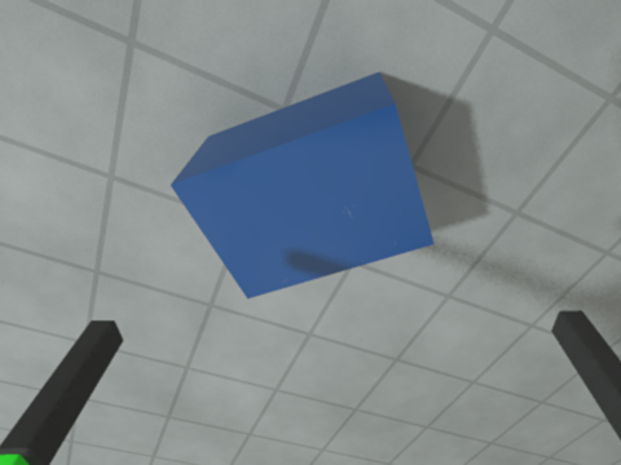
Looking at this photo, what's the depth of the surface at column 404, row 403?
0.268 metres
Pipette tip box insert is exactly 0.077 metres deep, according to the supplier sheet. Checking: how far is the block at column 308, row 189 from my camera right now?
0.127 metres
